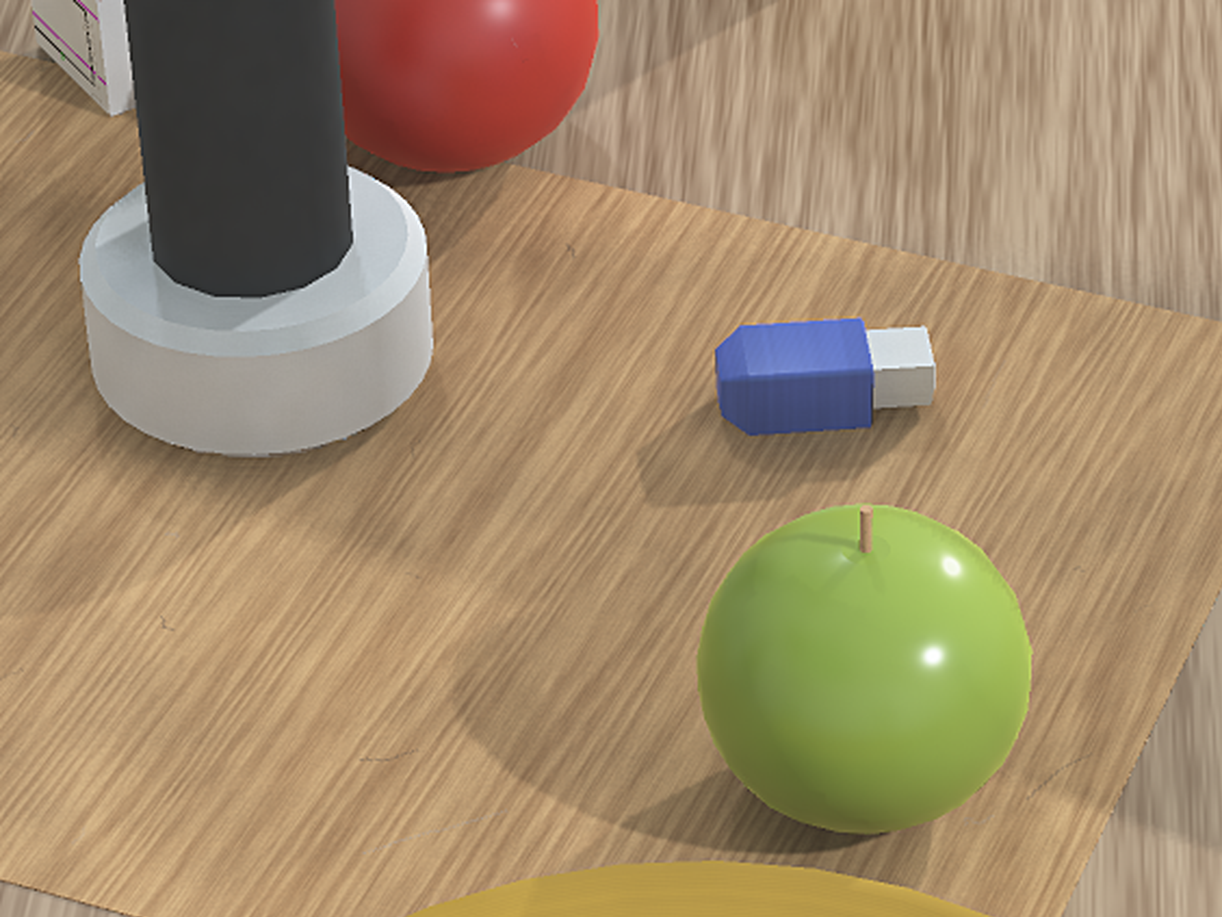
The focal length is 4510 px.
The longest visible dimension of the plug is 49mm.
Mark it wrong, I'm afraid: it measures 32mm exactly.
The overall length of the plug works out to 32mm.
